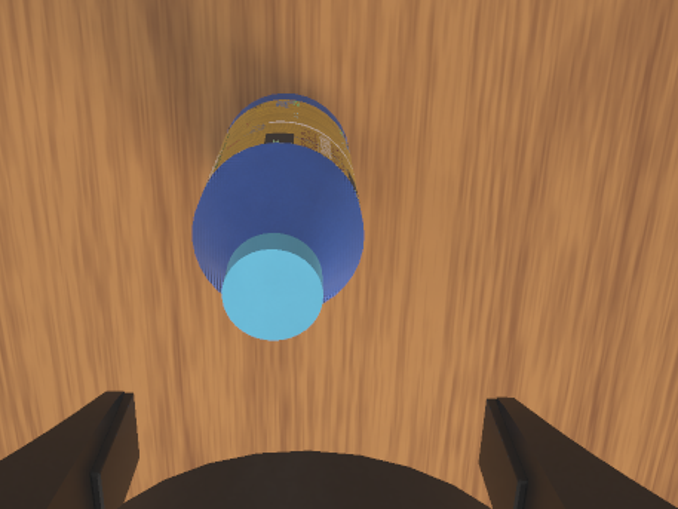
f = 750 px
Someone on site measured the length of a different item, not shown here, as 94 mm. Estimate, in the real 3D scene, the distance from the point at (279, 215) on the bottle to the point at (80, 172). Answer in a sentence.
I'd say 166 mm.
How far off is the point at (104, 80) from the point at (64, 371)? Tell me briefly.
Estimated: 161 mm.
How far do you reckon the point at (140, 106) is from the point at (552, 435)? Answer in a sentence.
It comes to 272 mm.
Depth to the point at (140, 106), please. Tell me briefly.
Roughly 350 mm from the viewpoint.
